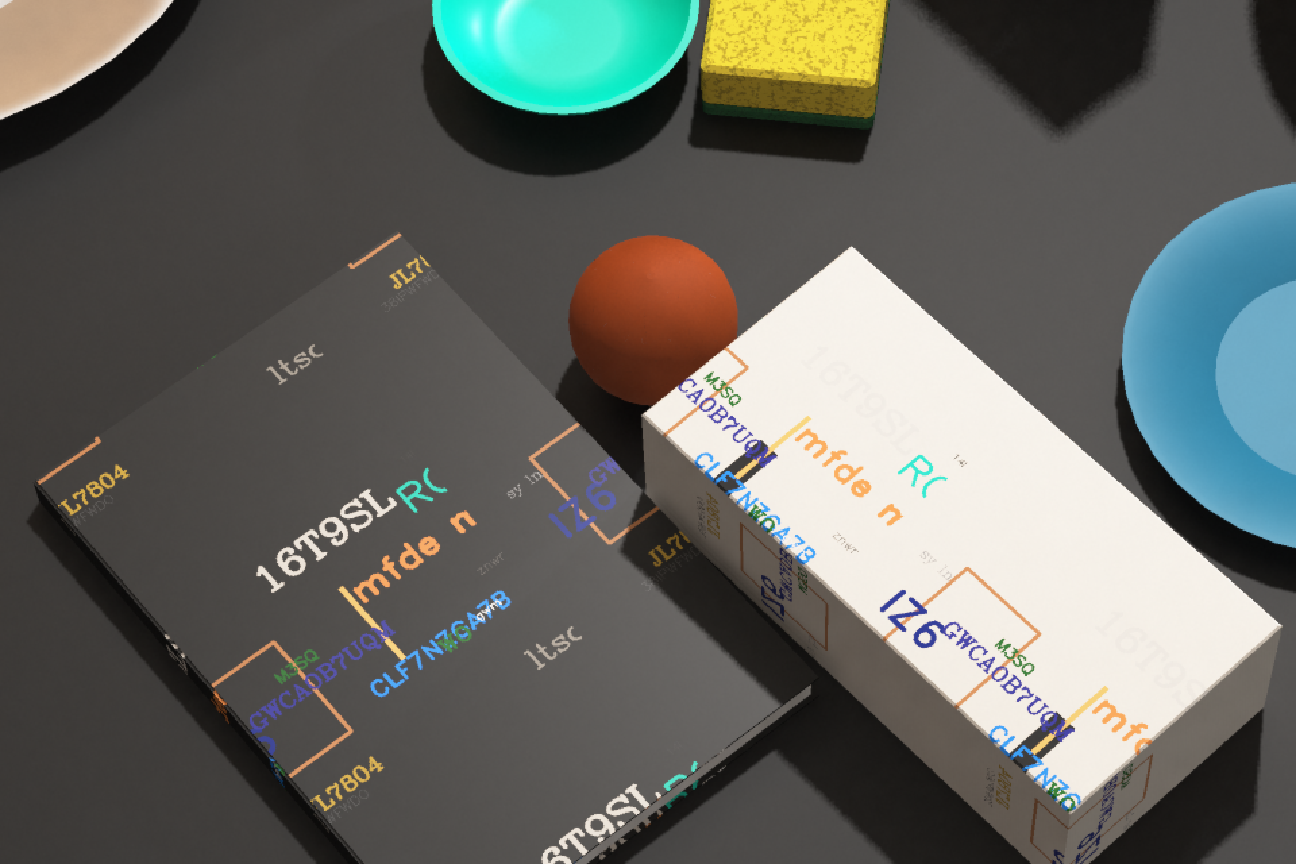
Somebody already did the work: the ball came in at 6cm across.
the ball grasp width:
6cm
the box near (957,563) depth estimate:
139cm
